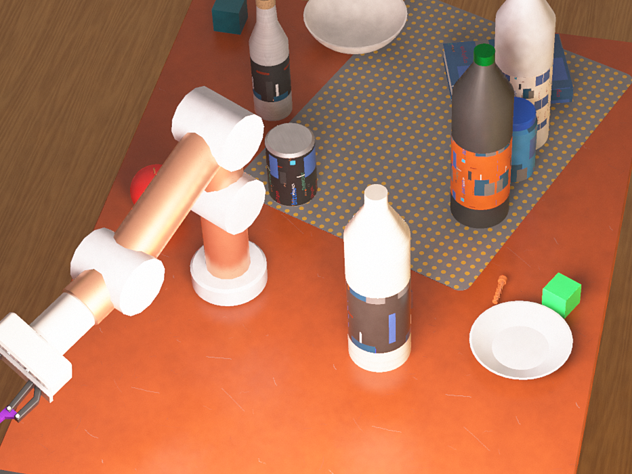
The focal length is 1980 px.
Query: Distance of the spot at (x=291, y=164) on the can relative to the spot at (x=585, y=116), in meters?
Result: roughly 0.5 m
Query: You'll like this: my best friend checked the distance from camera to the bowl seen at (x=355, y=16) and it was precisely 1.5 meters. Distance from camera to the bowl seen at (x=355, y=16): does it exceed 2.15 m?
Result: no
